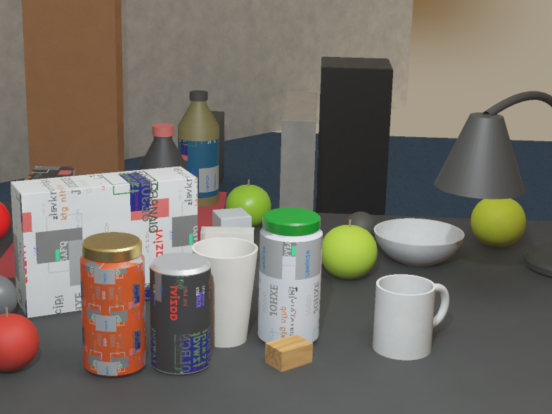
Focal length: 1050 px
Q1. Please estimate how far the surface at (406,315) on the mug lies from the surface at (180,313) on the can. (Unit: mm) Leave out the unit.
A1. 256

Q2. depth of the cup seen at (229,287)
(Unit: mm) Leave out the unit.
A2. 1178

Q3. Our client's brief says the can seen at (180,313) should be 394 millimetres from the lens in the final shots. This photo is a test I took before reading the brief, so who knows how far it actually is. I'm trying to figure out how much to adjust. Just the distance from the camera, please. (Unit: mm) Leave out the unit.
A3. 1108

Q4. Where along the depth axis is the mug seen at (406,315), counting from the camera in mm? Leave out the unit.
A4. 1171

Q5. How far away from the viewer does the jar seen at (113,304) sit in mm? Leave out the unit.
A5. 1093

